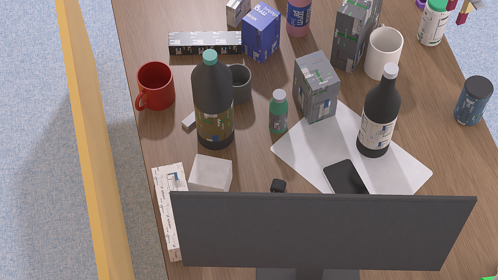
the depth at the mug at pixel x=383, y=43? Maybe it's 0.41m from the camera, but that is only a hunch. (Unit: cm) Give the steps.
True size ≈ 7.9 cm
Edge pixels: (367, 48), (399, 57)
Size in pixels = √((399 - 367)² + (57 - 48)²) = 33 px
Focal length ≈ 810 px
Depth = focal length × true size / size in pixels = 810 × 7.9 / 33 = 193.9 cm
